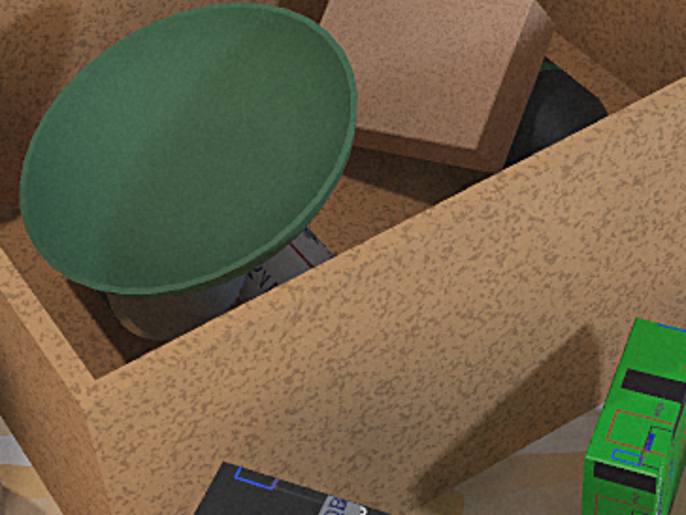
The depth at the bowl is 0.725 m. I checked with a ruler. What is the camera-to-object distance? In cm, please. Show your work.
Distance ≈ 72.5 cm (given)
Answer: 72.5 cm
